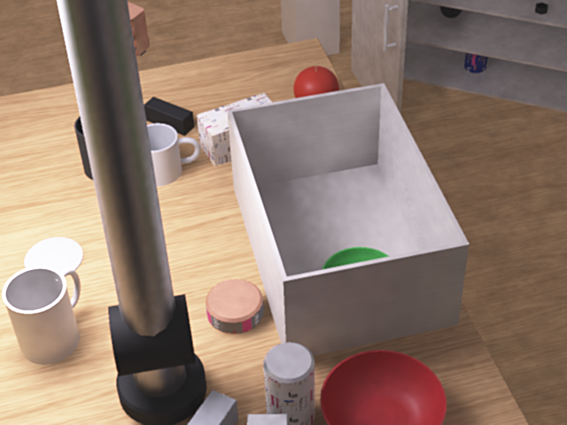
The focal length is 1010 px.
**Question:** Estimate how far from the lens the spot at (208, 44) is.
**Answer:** About 3.18 m.

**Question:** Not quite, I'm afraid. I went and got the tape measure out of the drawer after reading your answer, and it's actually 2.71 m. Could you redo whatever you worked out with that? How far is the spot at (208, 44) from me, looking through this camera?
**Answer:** No need to estimate: it's 2.71 m.

